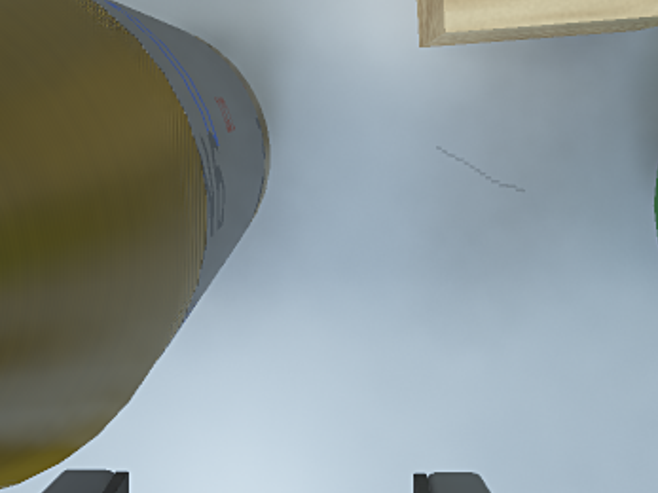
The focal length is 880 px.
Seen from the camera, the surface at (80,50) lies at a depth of 7.7 cm.
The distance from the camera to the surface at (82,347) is 7.4 cm.
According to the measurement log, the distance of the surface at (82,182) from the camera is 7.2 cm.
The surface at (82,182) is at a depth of 7.2 cm.
